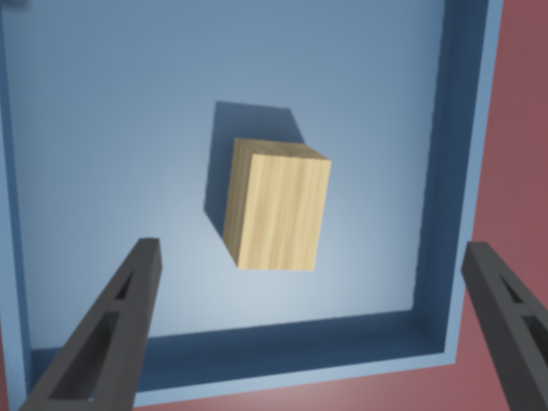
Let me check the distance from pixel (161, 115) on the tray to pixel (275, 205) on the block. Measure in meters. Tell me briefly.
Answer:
About 0.054 m.
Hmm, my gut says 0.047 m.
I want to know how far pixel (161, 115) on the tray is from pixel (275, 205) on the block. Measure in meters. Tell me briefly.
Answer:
I get 0.054 m.
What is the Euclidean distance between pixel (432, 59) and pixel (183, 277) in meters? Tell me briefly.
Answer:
Approximately 0.133 m.
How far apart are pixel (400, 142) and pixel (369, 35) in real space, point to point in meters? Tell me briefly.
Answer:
~0.046 m
